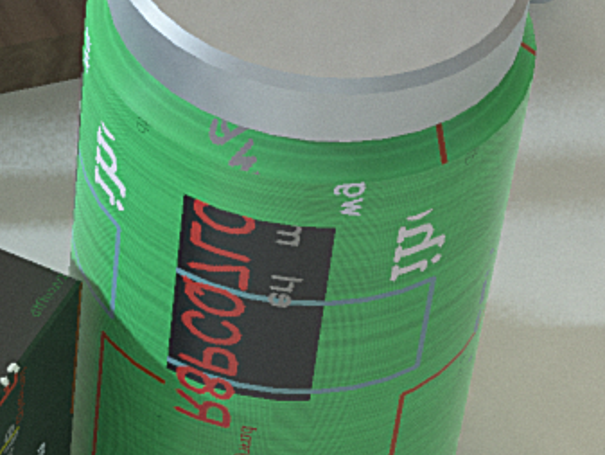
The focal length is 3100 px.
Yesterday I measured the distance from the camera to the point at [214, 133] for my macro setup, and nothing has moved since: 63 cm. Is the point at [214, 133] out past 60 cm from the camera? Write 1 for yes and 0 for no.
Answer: 1
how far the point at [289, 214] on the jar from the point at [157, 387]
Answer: 7 cm.
